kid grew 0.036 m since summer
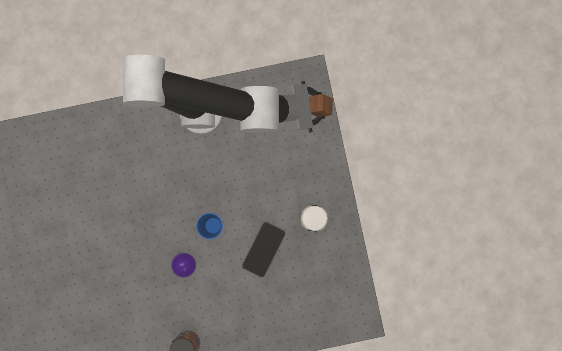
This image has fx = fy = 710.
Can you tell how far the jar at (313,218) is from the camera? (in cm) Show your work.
Actual size ≈ 7.1 cm
Edges: (299, 218), (327, 218)
Size in the image = 327 − 299 = 28 px
Depth = focal length × actual size ÷ size in the image = 710 × 7.1 ÷ 28 = 180.0 cm
